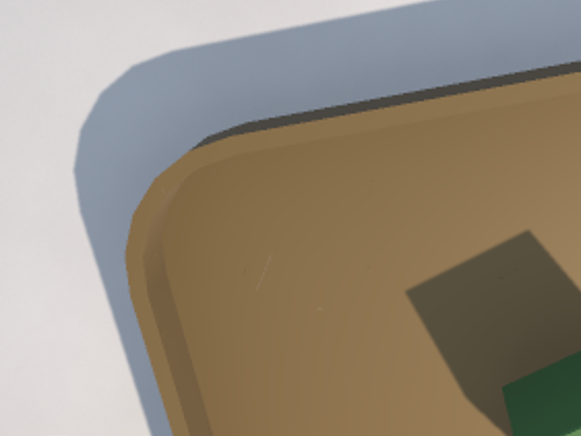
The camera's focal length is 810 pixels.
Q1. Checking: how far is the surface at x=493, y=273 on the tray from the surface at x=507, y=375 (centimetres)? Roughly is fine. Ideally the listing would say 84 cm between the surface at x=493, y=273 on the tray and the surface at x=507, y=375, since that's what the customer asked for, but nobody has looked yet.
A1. 3 cm

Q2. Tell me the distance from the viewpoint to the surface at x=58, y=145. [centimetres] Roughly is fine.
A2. 24 cm

